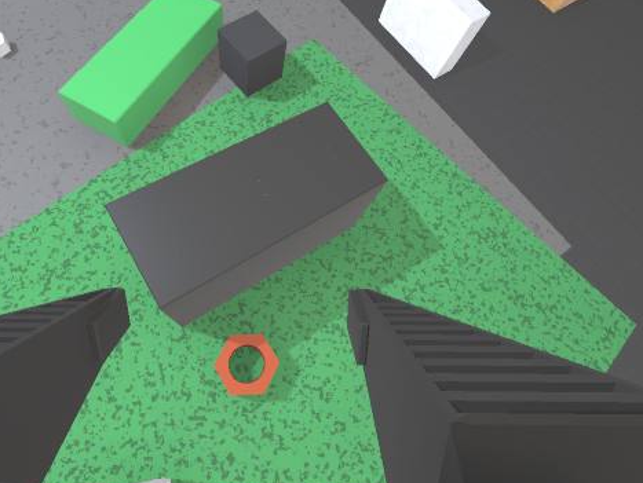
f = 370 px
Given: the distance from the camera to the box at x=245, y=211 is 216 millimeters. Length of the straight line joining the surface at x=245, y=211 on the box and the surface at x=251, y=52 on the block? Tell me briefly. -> Straight line: 170 millimeters.
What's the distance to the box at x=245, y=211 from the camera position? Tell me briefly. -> The camera is 216 millimeters from the box at x=245, y=211.
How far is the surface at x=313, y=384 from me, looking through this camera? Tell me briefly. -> It's 272 millimeters away.
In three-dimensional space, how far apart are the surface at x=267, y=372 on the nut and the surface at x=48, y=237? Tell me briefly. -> 196 millimeters
